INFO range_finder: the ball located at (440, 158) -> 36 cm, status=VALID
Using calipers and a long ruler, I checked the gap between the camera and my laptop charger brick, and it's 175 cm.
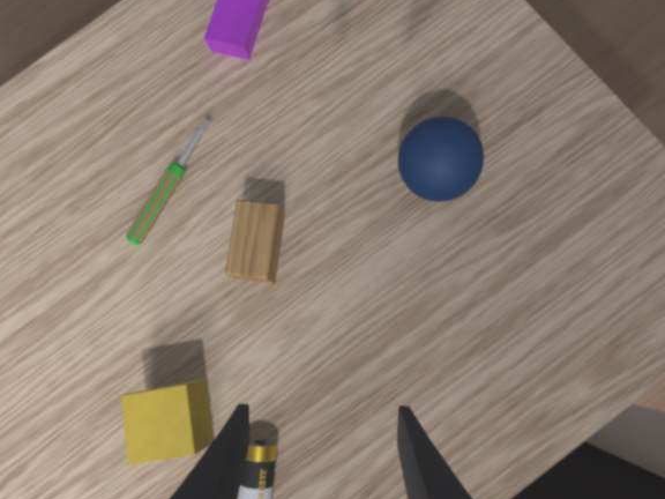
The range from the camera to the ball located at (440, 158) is 36 cm.
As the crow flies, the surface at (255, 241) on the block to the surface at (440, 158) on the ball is 15 cm.
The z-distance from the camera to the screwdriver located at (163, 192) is 42 cm.
